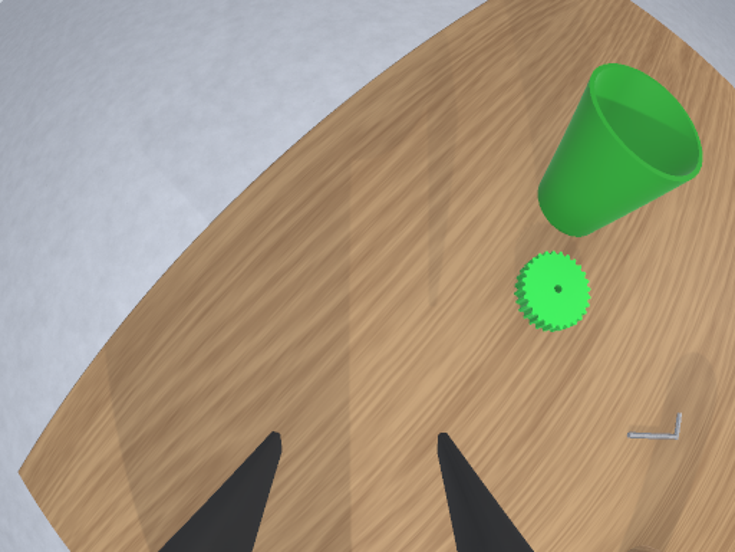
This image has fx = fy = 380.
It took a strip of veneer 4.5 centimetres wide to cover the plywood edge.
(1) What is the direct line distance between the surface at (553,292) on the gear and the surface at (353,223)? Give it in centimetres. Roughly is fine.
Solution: 13
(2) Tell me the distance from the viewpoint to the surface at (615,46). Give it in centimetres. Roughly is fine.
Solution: 30
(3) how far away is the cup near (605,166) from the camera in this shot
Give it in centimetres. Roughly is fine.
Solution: 16
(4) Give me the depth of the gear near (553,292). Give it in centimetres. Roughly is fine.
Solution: 21
